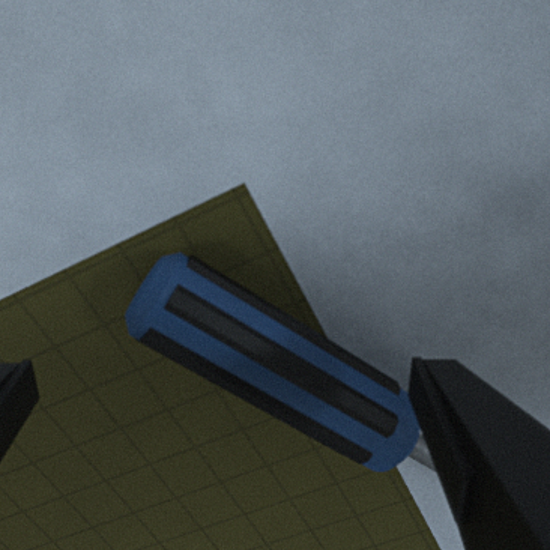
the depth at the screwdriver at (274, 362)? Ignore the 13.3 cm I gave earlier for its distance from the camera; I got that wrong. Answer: about 11.9 cm
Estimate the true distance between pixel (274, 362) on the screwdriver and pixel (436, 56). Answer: about 7.4 cm
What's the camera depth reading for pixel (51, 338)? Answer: about 14.3 cm
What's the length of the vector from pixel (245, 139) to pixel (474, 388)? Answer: about 6.9 cm
